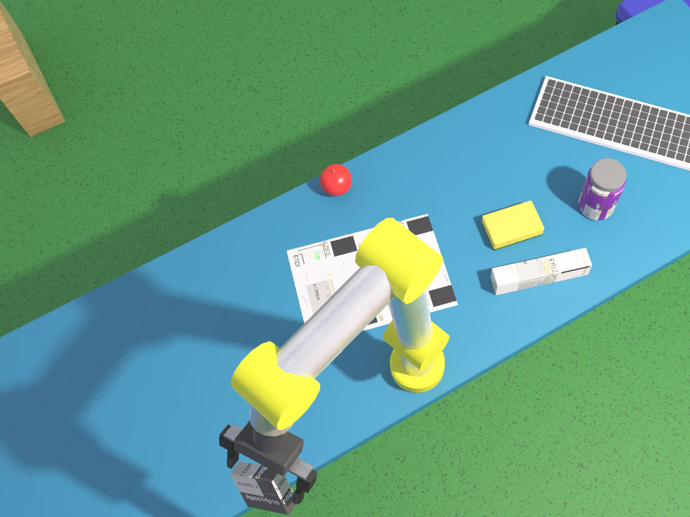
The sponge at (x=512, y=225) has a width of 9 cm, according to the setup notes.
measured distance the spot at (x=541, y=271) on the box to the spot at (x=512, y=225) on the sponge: 14 cm.
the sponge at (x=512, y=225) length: 13 cm.
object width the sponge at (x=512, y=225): 9 cm.
